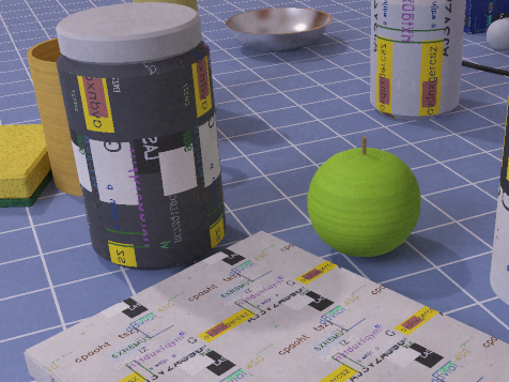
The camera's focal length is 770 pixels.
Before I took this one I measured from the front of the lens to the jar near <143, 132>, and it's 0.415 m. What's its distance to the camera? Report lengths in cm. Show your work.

Distance ≈ 41.5 cm (as stated)
Answer: 41.5 cm
